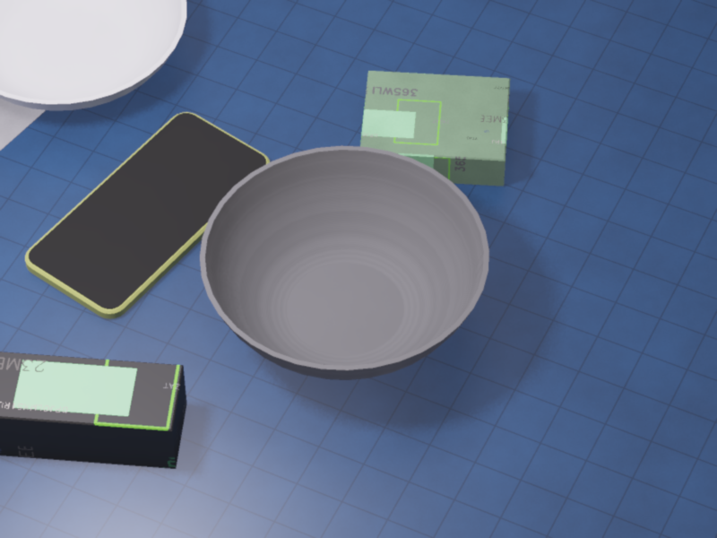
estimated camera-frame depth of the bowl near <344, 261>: 5.3 ft
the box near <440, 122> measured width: 0.3 ft
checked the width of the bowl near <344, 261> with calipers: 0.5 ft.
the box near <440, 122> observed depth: 5 ft
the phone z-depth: 5 ft
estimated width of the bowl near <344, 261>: 0.5 ft
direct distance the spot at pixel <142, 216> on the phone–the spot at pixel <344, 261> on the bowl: 0.4 ft
